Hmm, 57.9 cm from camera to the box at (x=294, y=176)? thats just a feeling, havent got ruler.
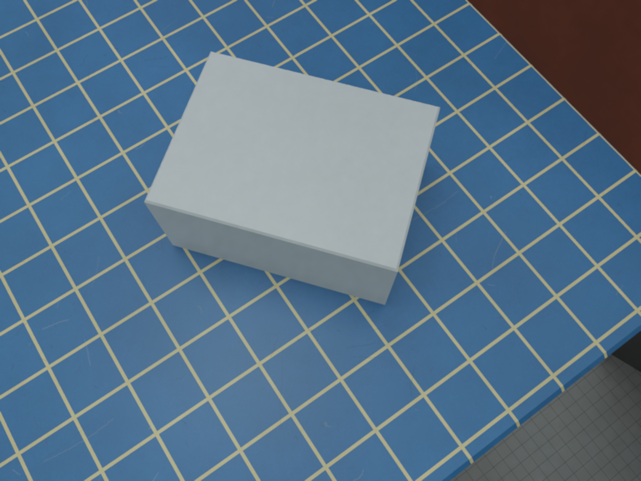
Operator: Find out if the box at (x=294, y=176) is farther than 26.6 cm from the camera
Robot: no
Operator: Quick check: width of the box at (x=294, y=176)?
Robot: about 9.3 cm
